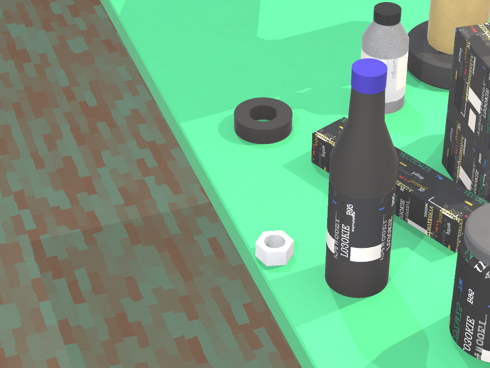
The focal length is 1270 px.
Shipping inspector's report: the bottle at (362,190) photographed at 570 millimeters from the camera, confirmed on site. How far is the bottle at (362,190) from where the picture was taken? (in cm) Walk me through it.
Distance from the camera ≈ 57.0 cm (from the question)
Answer: 57.0 cm
